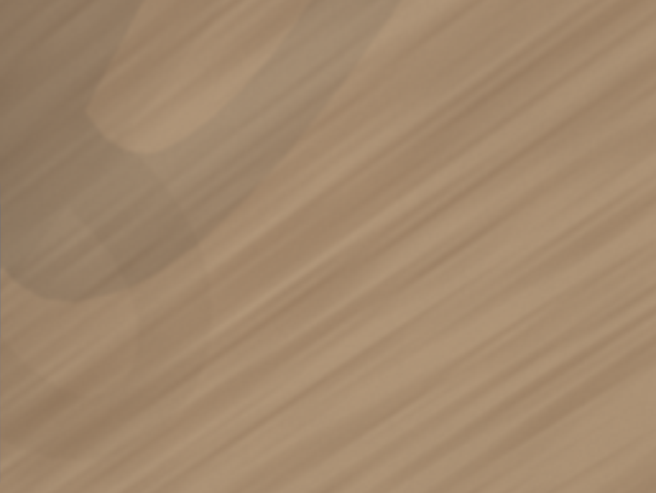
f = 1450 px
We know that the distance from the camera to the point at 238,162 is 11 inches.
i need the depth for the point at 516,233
11.7 inches
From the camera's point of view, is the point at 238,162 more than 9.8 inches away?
yes
